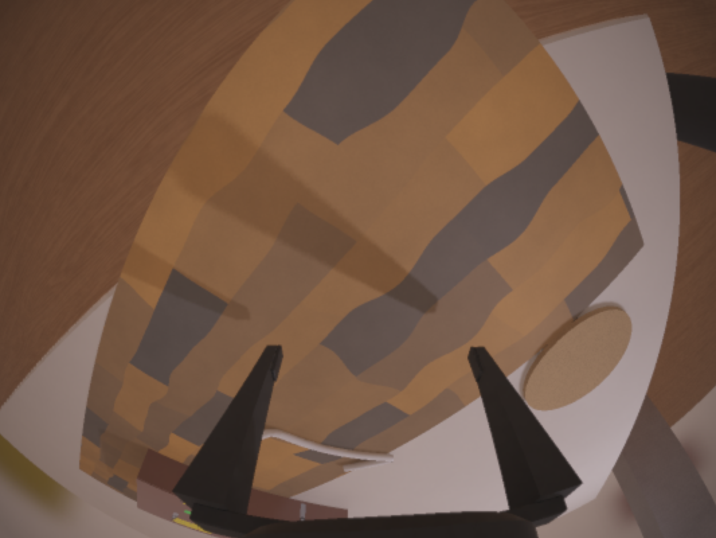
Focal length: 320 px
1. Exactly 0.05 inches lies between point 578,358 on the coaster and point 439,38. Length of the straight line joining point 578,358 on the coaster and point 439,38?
Roughly 7.8 inches. The 0.05 inches figure must have the wrong number or unit.
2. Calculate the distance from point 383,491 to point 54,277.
59.4 inches
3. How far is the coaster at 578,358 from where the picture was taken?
6.5 inches
